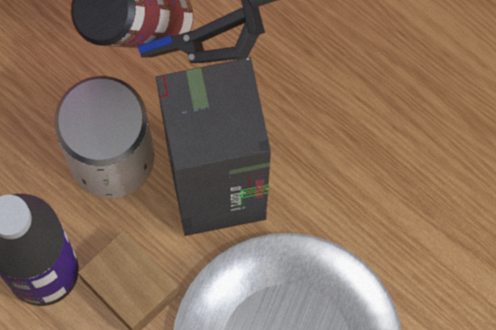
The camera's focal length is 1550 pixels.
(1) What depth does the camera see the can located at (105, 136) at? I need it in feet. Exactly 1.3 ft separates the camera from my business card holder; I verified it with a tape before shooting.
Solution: Somewhere near 4 ft.
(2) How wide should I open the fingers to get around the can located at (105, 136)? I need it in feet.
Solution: Somewhere near 0.2 ft.
